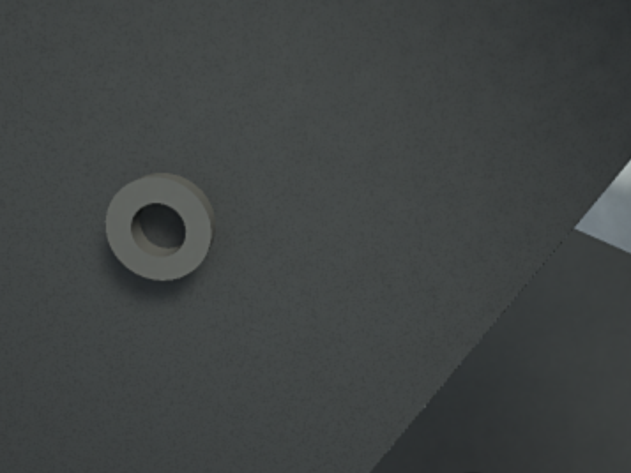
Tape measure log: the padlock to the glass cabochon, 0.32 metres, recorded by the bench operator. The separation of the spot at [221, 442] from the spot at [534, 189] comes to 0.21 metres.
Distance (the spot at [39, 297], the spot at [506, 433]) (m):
0.5
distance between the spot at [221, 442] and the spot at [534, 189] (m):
0.21
